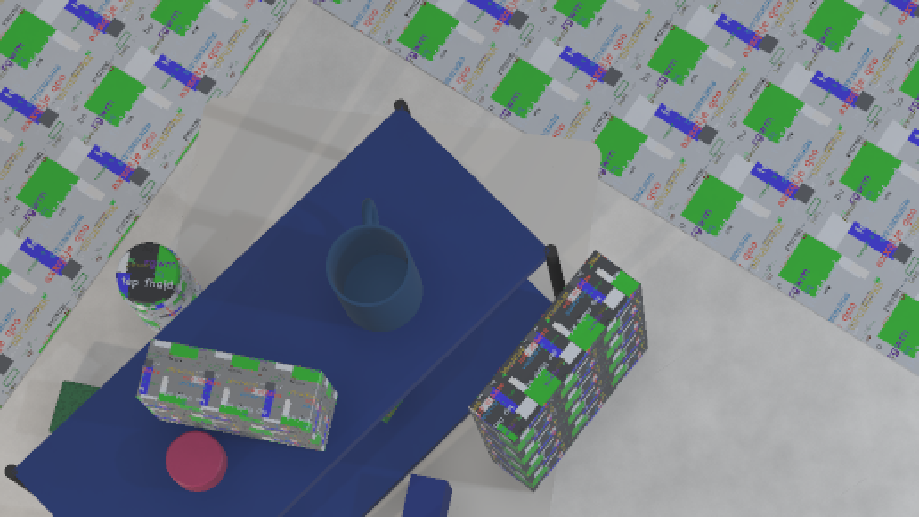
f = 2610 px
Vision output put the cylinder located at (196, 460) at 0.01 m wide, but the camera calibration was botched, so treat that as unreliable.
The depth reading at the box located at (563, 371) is 2.48 m.
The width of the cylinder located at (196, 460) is 0.06 m.
